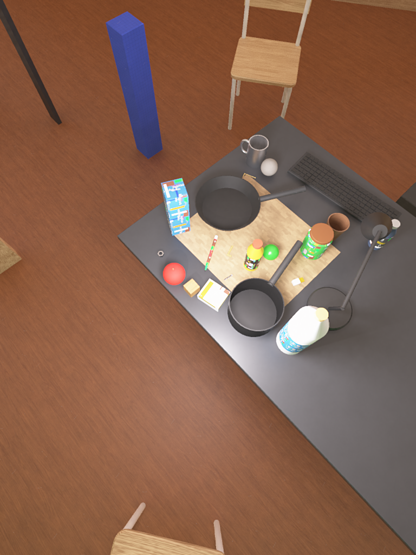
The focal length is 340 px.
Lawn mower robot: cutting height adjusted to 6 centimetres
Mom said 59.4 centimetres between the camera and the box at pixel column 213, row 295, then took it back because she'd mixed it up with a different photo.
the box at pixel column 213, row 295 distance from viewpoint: 109.9 centimetres
